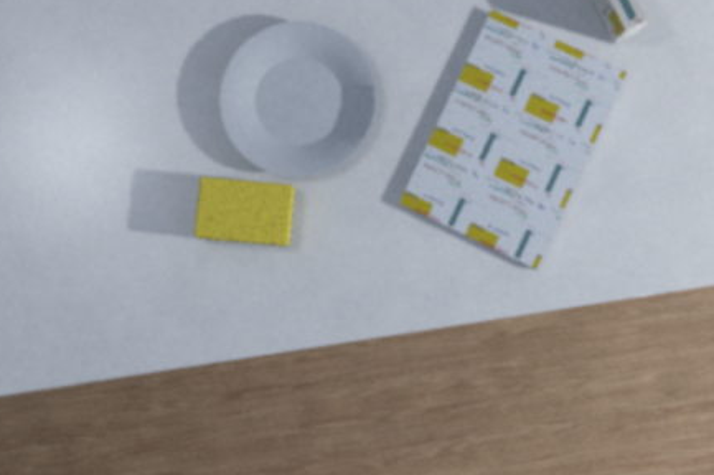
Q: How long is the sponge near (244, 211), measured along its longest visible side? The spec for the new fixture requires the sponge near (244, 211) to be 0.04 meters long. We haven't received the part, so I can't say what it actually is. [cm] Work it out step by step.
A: Distance from the camera ≈ 135.7 cm
Endpoints: (198, 207), (290, 215)
Span in pixels = √((290 - 198)² + (215 - 207)²) = 92 px
Focal length ≈ 1250 px
Actual span = distance from the camera · span in pixels / focal length = 135.7 · 92 / 1250 = 10.0 cm
